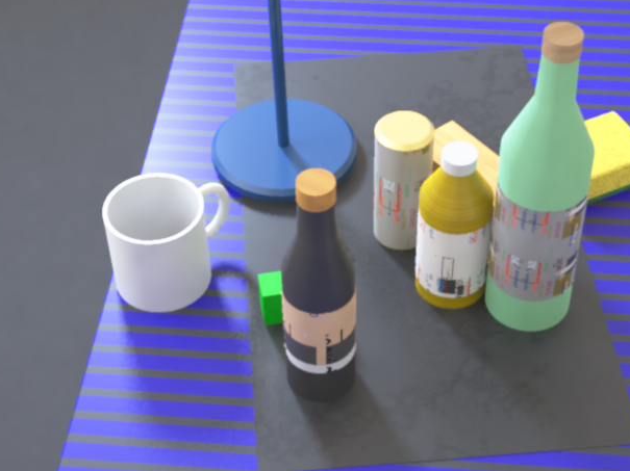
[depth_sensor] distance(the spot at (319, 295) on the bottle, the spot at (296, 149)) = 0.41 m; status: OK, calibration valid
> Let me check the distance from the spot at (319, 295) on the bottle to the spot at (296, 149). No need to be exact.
0.41 m
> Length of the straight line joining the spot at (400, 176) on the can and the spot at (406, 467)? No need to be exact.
around 0.33 m
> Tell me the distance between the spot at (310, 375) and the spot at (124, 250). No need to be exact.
around 0.25 m
